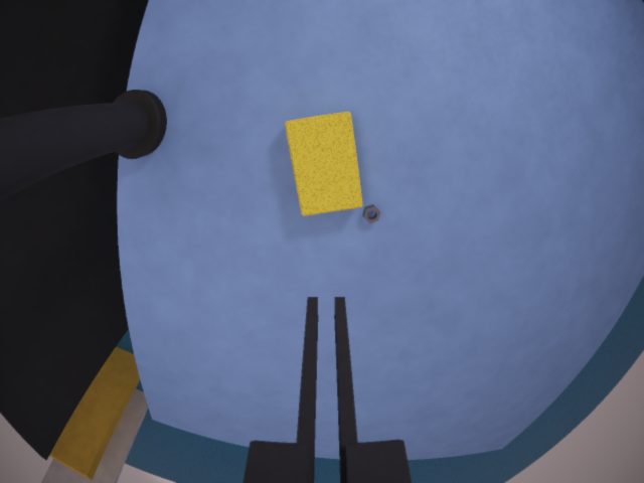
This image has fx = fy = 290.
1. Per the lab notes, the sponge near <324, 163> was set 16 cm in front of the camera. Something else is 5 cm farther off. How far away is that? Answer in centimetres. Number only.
21
